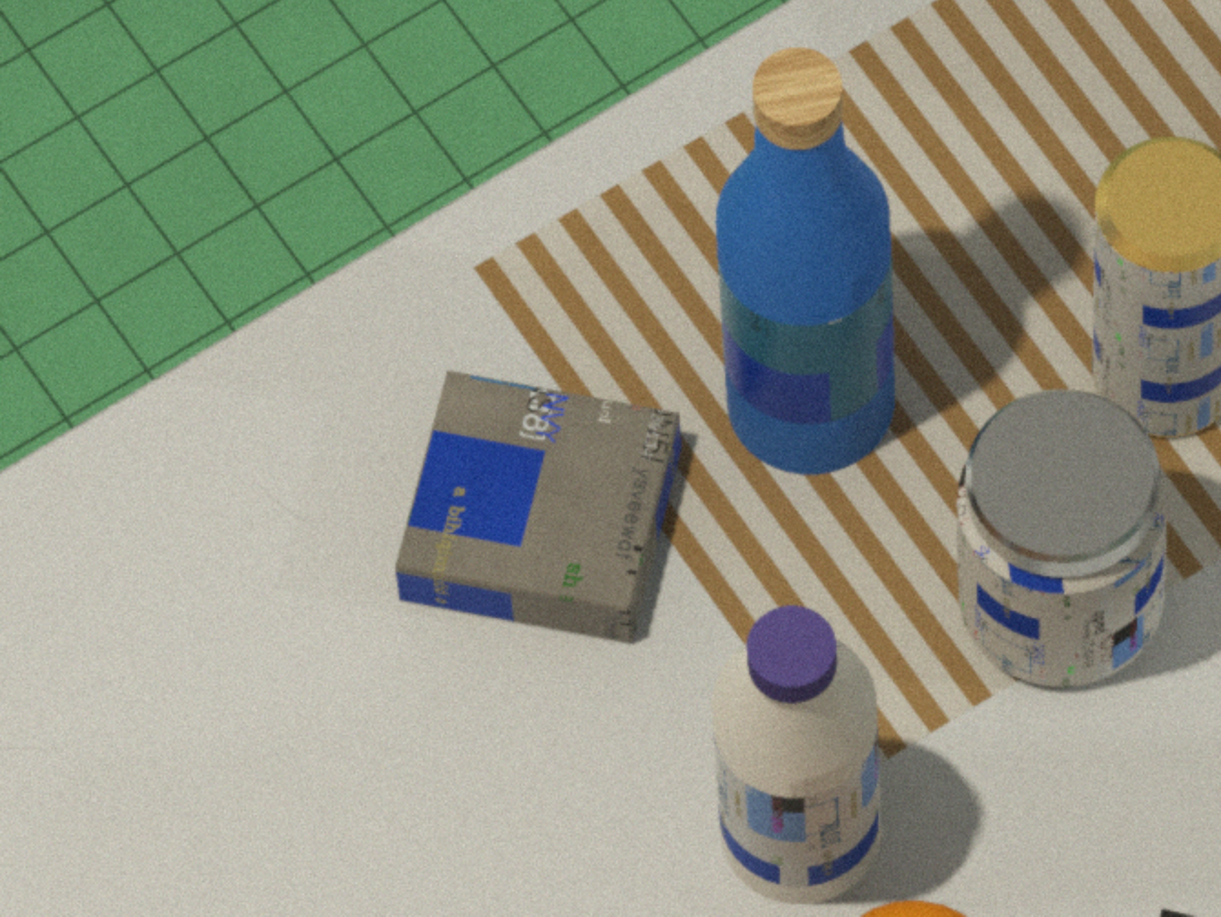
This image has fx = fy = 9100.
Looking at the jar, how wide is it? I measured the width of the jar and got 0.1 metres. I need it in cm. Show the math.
True span = 10.0 cm (as stated)
There's nothing to calculate: the width is 10.0 cm.
